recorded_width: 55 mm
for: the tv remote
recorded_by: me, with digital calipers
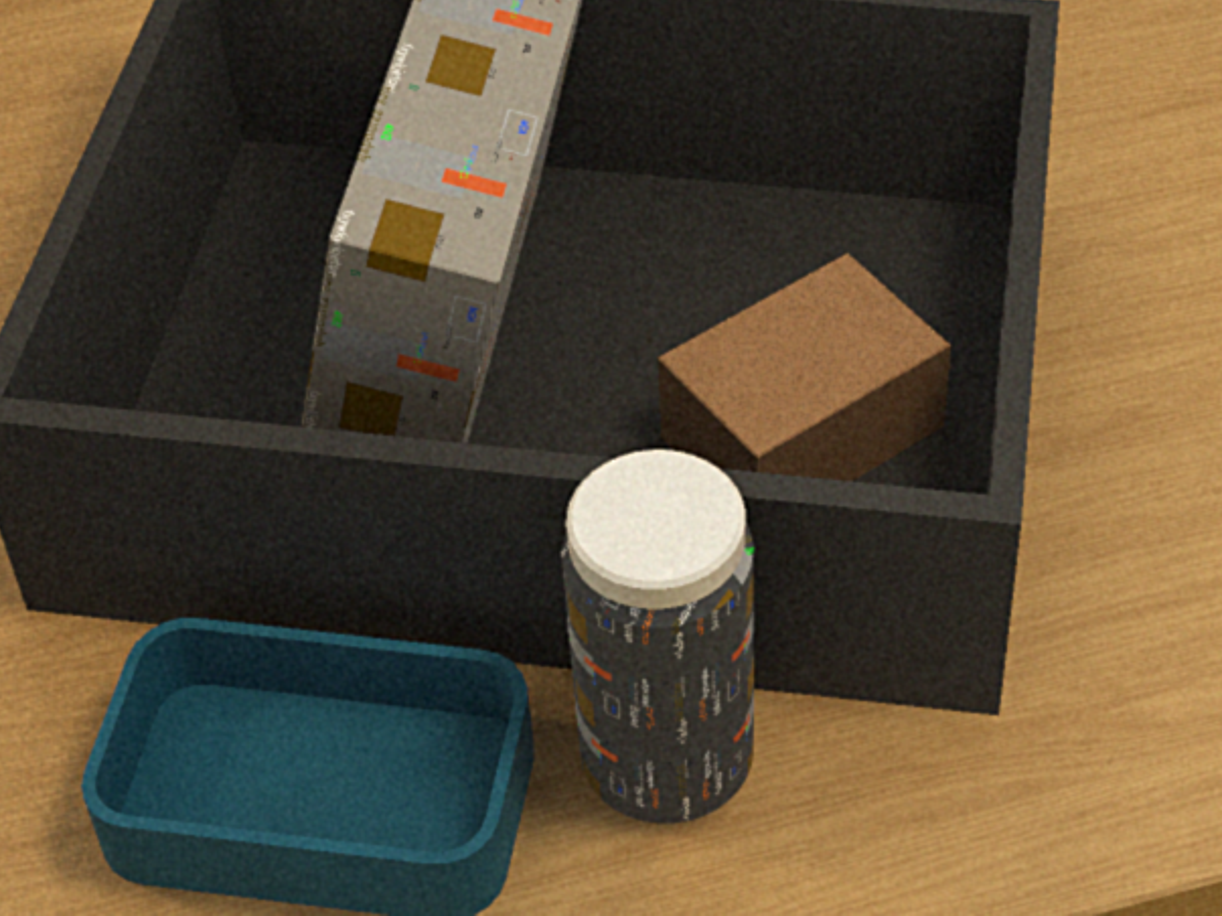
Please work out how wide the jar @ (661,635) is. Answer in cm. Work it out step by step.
Distance ≈ 89.4 cm
Edges: (570, 636), (752, 636)
Size in pixels = 752 - 570 = 182 px
Focal length ≈ 2510 px
Real size = distance × size in pixels / focal length = 89.4 × 182 / 2510 = 6.5 cm
